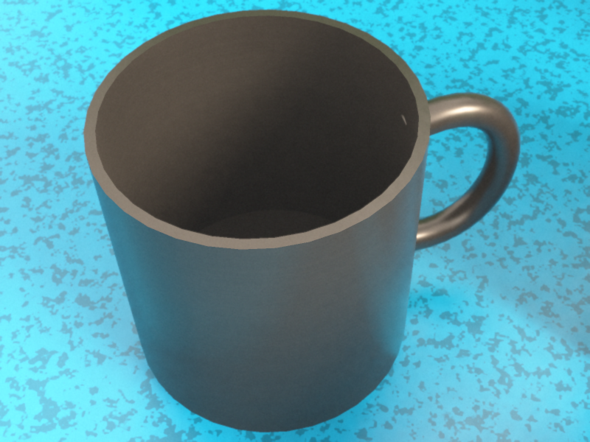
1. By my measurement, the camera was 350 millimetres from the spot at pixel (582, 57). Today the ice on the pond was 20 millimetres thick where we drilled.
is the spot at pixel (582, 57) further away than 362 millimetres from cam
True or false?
false
